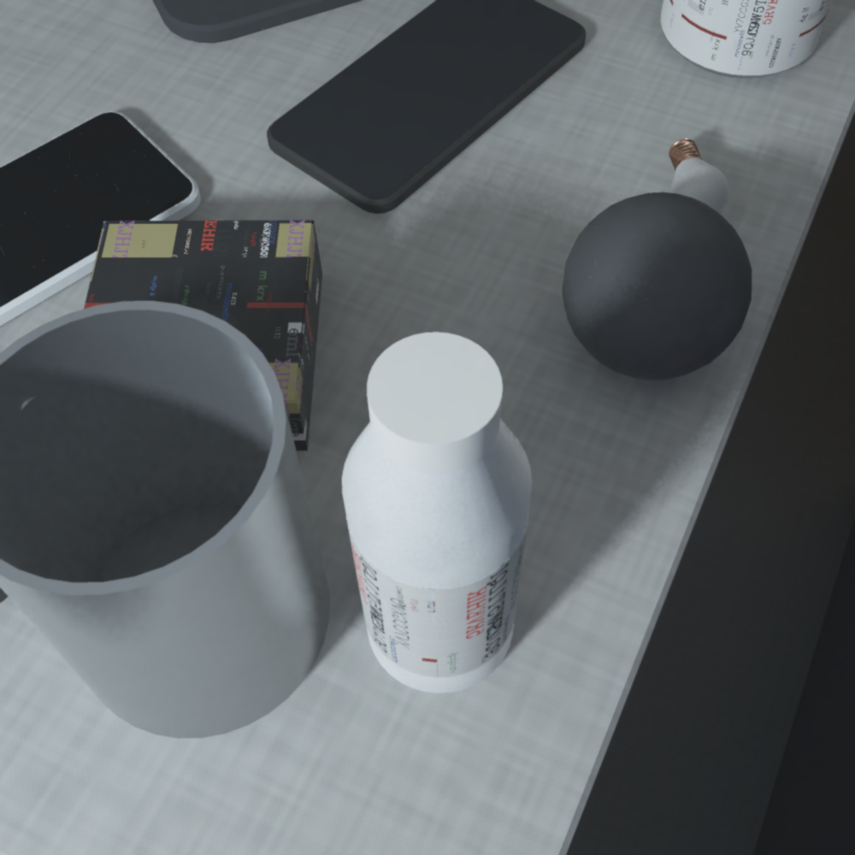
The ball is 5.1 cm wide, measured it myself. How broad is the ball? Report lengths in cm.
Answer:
5.1 cm, going by the figure you gave.
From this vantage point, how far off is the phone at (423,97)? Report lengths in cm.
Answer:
The depth is 38 cm.
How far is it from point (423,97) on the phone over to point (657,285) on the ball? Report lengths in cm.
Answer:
I get 14.3 cm.
